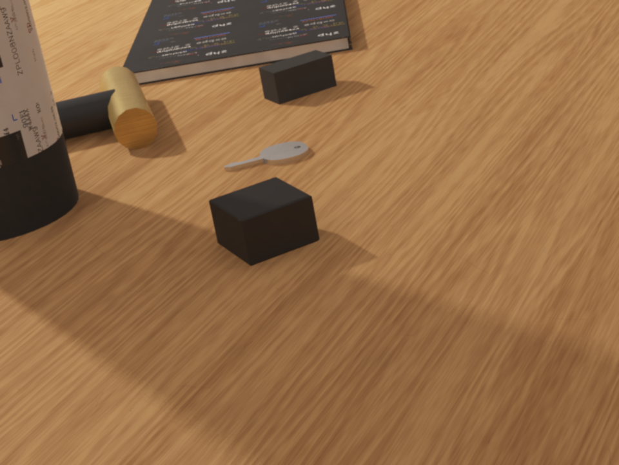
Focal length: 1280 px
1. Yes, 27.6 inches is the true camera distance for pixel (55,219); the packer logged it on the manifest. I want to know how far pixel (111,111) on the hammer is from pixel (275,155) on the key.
5.3 inches
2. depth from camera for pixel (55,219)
27.6 inches
